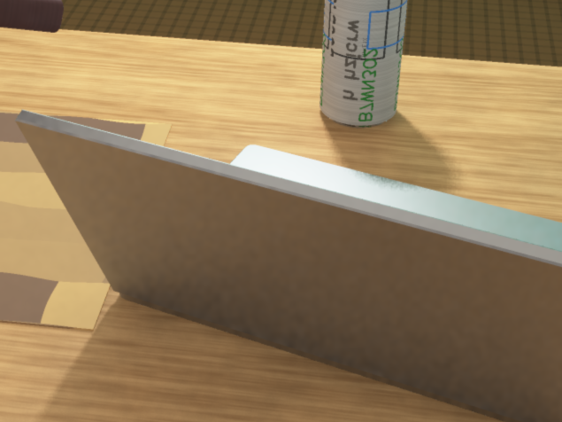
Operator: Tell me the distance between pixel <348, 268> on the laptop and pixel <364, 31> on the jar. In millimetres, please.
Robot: 370 mm.
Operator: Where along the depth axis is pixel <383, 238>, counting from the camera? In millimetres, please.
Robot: 541 mm.
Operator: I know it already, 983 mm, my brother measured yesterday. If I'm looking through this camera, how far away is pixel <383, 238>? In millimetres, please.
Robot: 983 mm.
